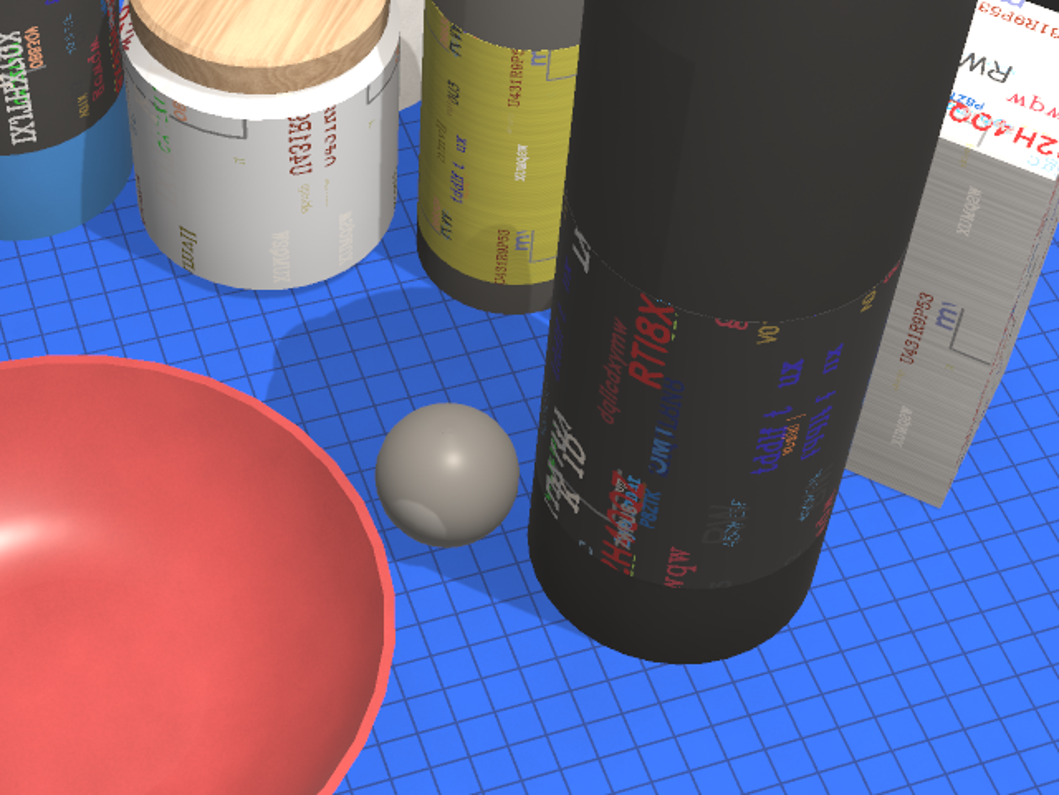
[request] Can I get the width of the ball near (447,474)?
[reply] 42 mm
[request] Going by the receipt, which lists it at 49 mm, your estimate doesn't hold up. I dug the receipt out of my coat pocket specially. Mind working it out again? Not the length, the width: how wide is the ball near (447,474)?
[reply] 49 mm
